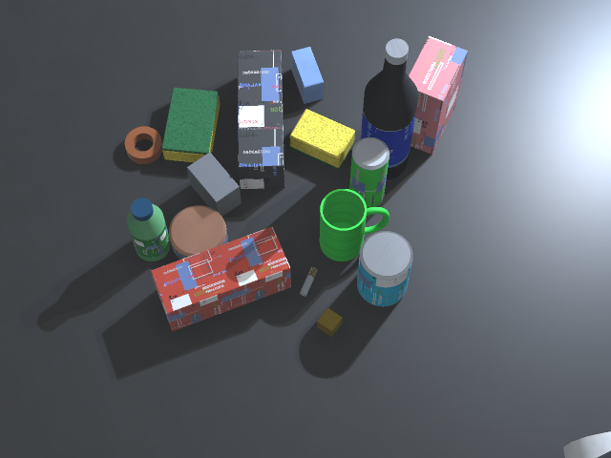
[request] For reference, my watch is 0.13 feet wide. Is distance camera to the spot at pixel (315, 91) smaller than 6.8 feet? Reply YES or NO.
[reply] YES
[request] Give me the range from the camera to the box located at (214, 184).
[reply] About 5.5 feet
